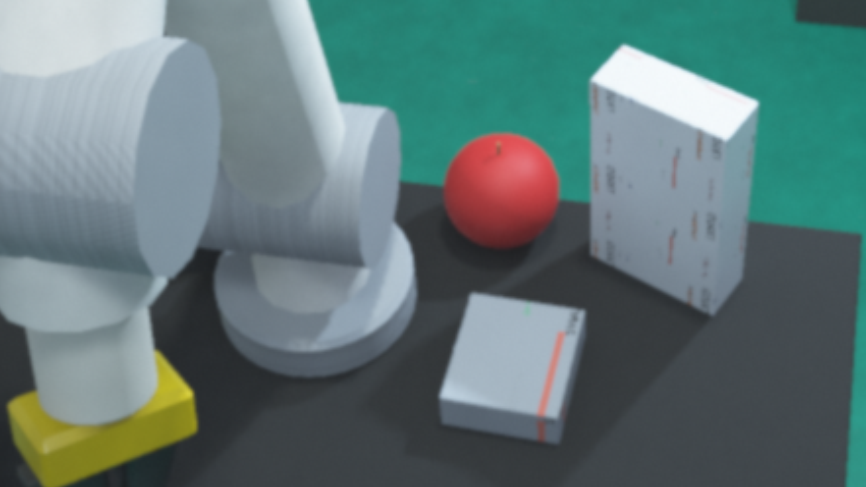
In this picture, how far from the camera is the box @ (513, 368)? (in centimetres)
~106.3 centimeters.

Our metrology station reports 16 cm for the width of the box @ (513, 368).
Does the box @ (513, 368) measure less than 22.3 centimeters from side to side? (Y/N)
Y.

